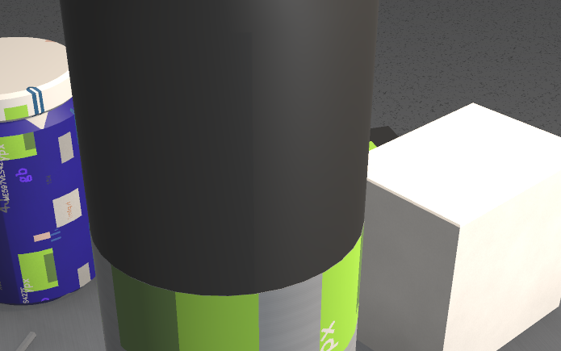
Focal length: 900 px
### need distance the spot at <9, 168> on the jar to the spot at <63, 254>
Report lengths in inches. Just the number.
2.4

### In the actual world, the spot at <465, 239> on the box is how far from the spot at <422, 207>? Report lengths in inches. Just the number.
0.9

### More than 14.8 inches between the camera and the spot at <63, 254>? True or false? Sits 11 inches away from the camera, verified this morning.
False

